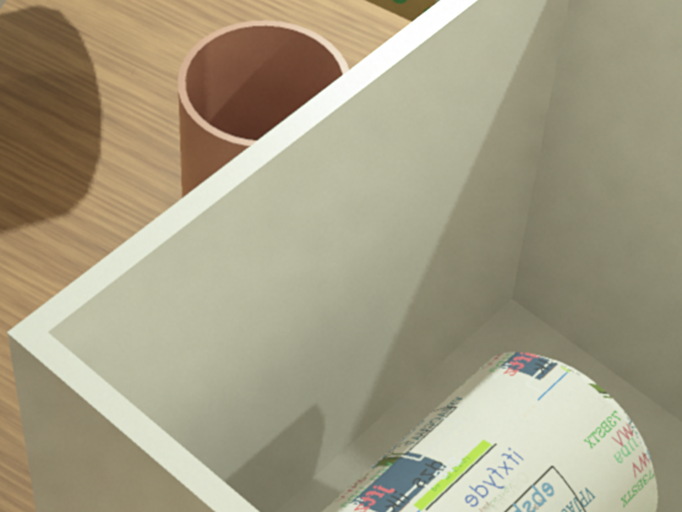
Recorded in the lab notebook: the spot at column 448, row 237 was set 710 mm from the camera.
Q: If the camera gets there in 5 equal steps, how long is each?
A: 142 mm
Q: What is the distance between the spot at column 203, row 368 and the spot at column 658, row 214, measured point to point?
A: 195 mm
